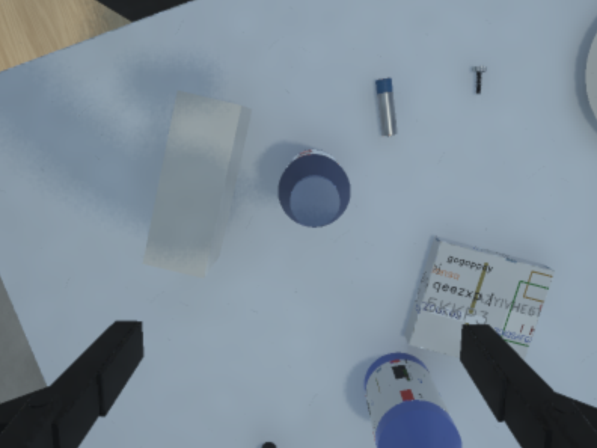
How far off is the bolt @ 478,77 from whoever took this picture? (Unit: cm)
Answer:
roughly 42cm
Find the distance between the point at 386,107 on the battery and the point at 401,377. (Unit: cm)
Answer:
roughly 23.7cm
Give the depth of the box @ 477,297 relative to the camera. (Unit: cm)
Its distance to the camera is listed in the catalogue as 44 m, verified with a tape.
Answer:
I think there's been a mix-up: it looks like 44.3cm, not 44 m.
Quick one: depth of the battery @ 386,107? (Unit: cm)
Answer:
roughly 42.1cm
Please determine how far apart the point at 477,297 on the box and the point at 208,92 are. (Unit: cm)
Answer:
roughly 30.7cm
